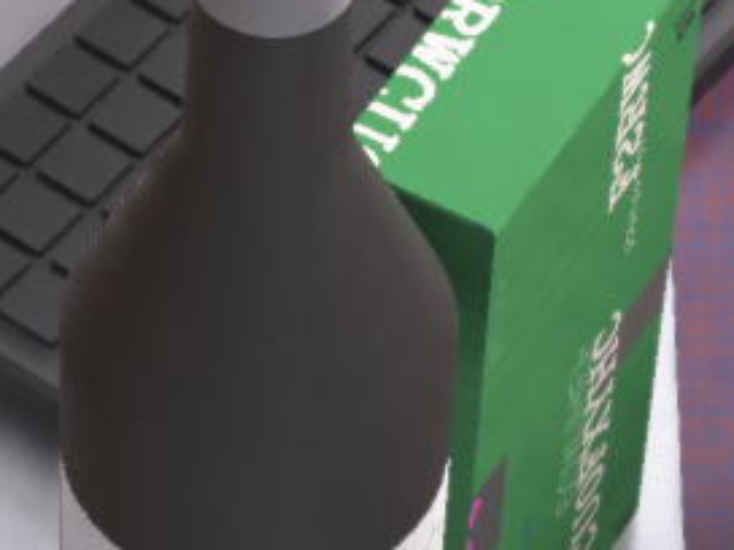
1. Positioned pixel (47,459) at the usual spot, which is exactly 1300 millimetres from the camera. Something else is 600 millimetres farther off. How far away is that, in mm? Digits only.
1900
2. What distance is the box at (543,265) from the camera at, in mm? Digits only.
1146
